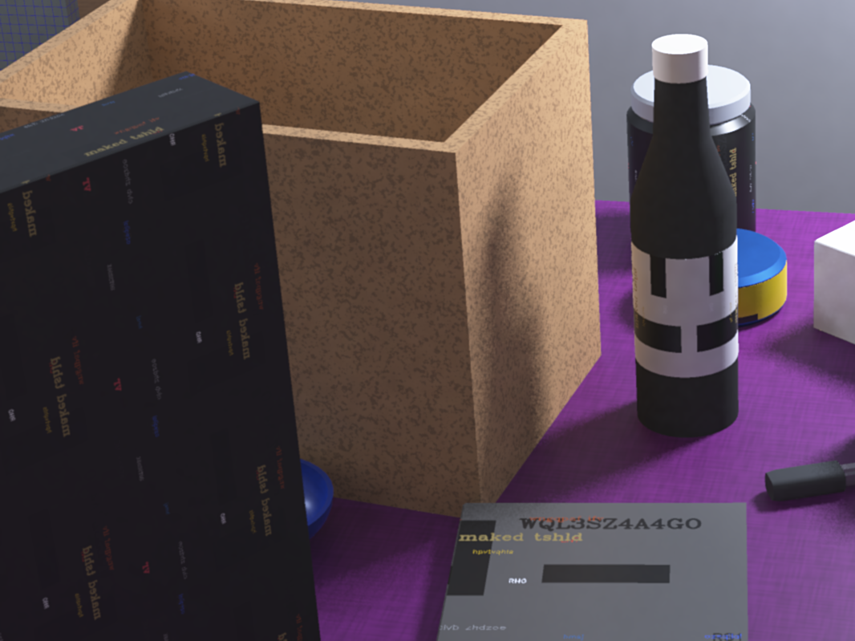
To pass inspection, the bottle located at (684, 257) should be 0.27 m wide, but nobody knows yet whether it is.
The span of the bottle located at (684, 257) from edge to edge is 0.06 m.
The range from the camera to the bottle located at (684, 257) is 1.25 m.
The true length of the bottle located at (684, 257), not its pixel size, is 0.24 m.
